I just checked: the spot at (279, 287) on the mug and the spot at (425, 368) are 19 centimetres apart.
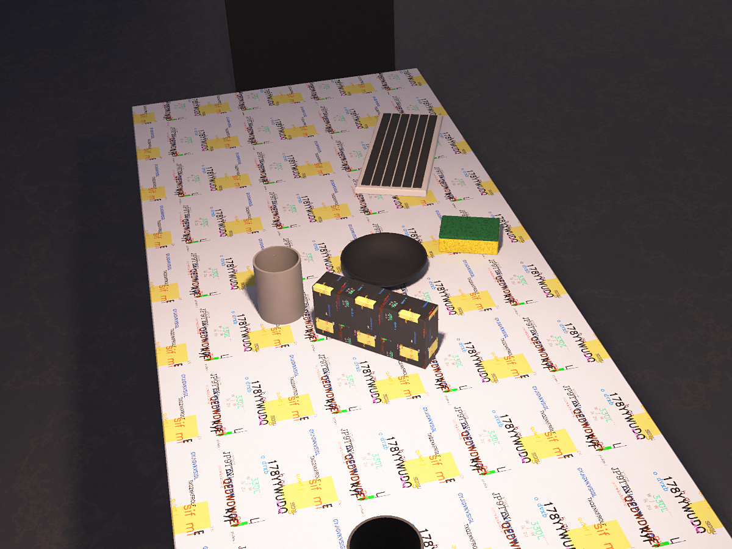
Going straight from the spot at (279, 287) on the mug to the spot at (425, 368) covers 19 centimetres.
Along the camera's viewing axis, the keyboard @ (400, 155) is 144 centimetres out.
